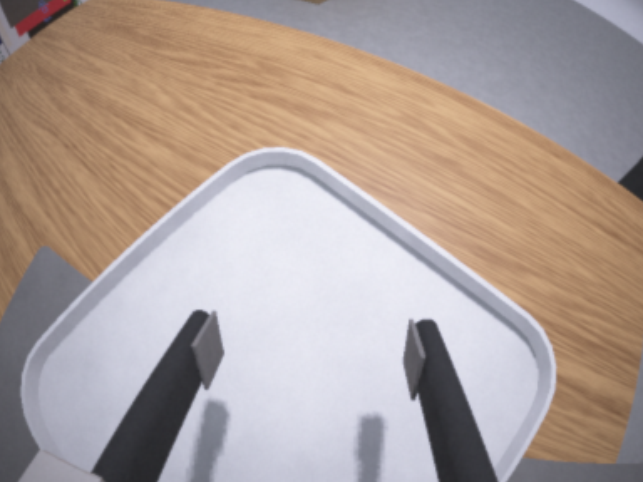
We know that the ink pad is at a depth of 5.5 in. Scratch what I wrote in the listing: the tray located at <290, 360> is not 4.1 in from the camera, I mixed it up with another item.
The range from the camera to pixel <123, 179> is 9.7 in.
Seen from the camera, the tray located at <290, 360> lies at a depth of 7.2 in.
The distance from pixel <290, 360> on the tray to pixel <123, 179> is 7.9 in.
